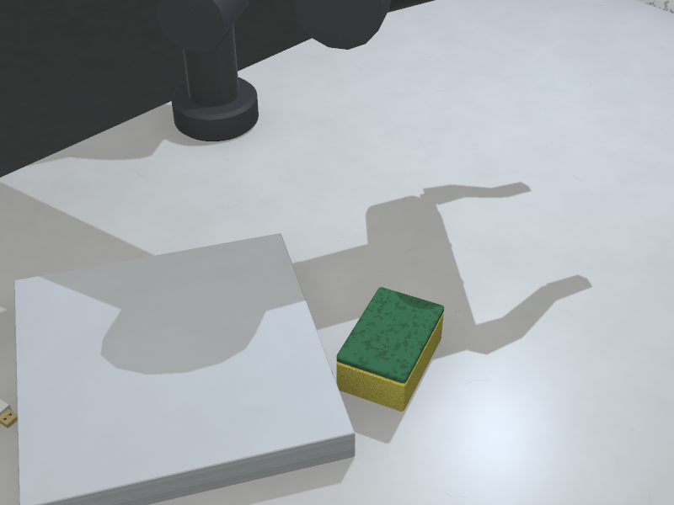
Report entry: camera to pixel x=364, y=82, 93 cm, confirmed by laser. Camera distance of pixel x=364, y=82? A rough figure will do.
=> 93 cm from the camera.
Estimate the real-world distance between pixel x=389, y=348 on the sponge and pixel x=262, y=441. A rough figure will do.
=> It comes to 10 cm.
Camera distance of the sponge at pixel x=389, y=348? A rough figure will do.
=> It's 61 cm away.
